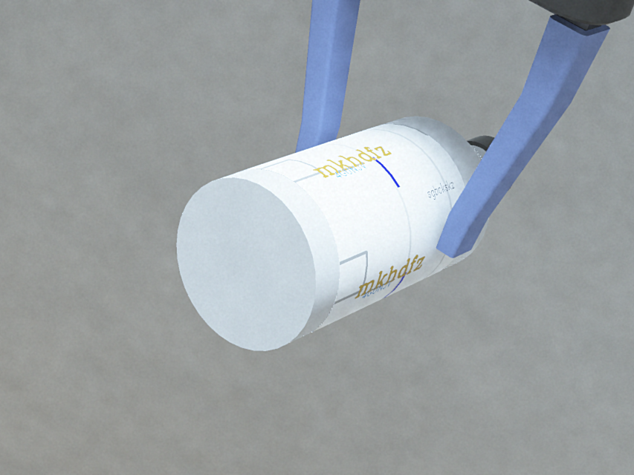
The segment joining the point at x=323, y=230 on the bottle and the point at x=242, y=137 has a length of 49 cm.
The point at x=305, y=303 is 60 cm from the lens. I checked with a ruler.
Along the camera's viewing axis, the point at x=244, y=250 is 61 cm out.
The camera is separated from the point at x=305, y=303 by 60 cm.
